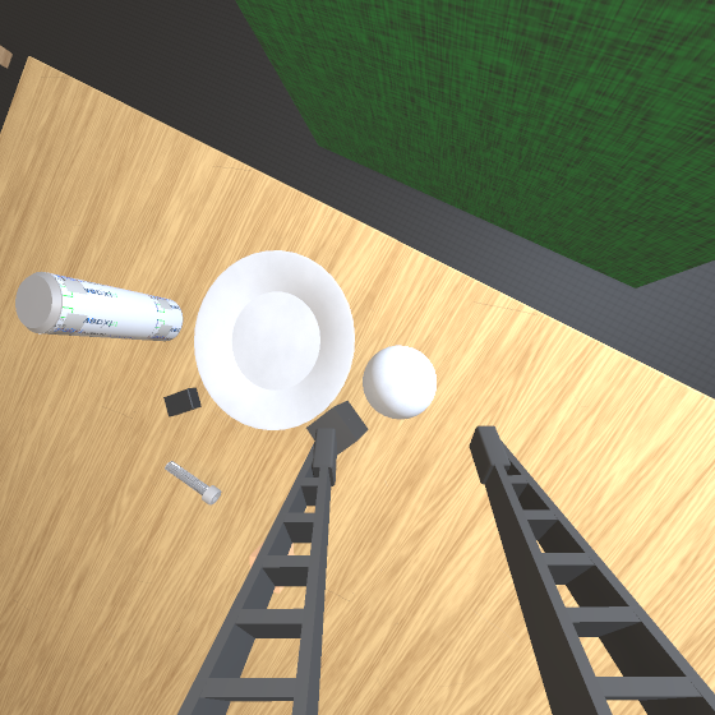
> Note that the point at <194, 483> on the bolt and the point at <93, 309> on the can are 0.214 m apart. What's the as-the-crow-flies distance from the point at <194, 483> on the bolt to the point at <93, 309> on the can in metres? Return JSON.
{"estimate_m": 0.214}
